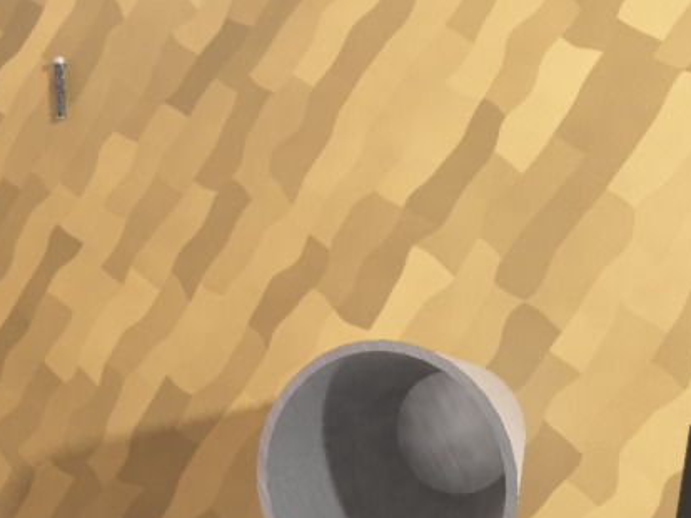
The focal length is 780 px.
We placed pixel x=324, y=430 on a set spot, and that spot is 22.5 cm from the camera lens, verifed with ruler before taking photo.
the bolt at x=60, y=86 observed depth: 33.3 cm.
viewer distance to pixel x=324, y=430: 22.5 cm.
